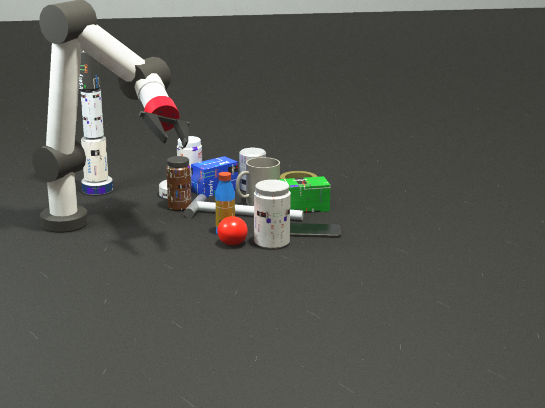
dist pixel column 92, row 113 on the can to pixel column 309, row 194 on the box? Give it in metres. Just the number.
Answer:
0.62
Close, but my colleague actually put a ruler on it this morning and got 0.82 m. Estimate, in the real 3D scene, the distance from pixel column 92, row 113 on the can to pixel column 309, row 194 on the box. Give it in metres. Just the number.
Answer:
0.82
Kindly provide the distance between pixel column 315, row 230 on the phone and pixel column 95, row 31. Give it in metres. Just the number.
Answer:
0.93
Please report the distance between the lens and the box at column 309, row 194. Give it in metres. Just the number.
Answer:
3.01
